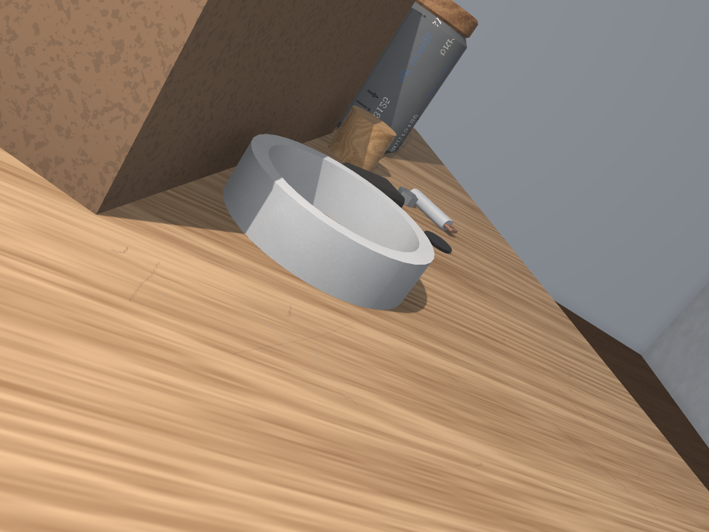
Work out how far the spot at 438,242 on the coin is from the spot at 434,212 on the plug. 0.046 m
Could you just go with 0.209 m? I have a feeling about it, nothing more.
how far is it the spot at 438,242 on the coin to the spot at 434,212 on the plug 0.046 m
